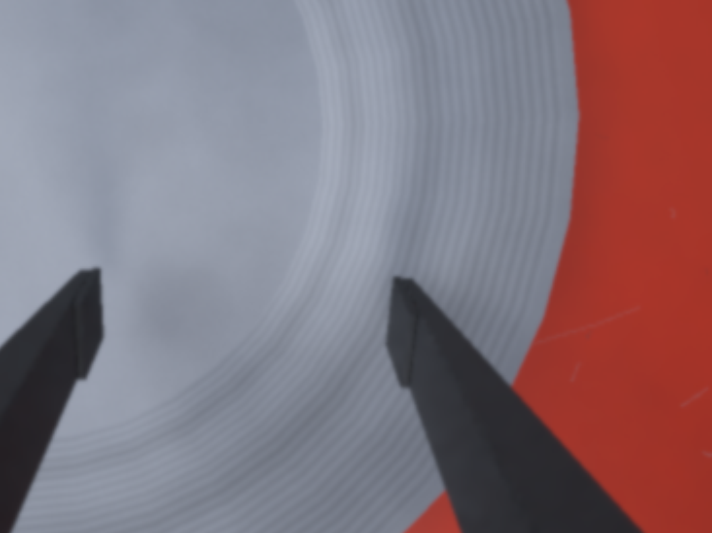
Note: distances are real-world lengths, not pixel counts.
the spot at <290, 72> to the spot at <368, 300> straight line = 6 centimeters.
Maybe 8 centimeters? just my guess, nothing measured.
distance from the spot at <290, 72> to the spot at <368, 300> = 6 centimeters.
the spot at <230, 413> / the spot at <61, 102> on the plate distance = 8 centimeters.
